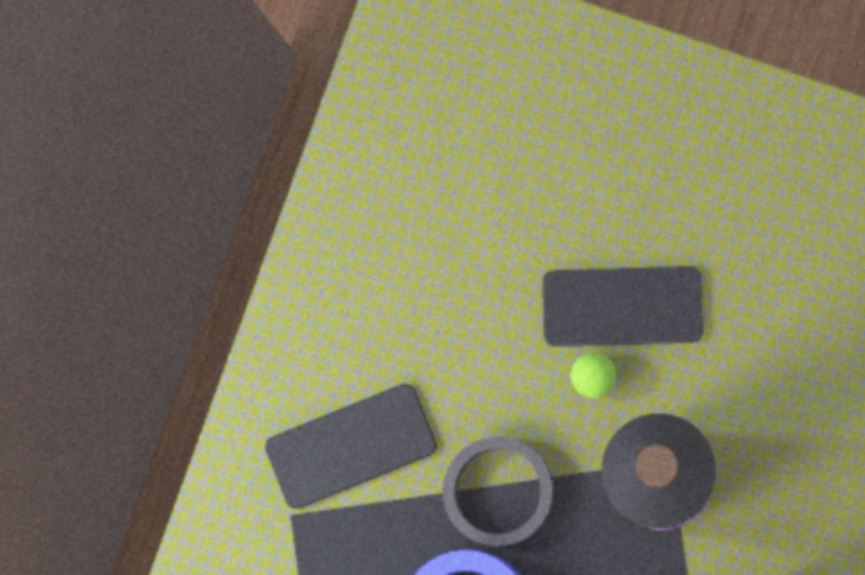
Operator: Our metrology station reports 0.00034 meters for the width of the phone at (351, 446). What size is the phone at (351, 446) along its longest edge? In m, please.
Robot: 0.14 meters
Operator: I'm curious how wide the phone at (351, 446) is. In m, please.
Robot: I think there's been a mix-up: it looks like 0.07 meters, not 0.00034 meters.
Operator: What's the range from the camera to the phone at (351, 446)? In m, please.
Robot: 1.64 meters
